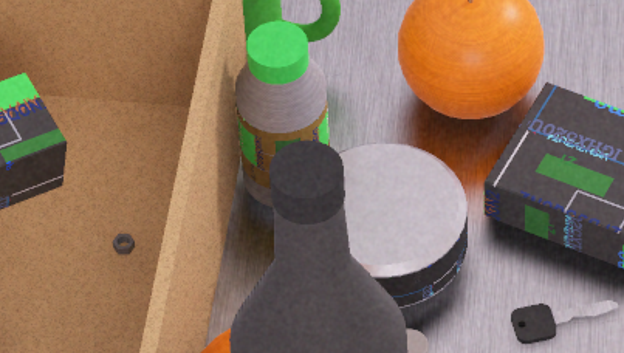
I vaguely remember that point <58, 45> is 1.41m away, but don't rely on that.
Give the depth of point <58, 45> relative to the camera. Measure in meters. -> 1.79m
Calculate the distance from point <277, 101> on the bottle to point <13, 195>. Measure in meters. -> 0.14m
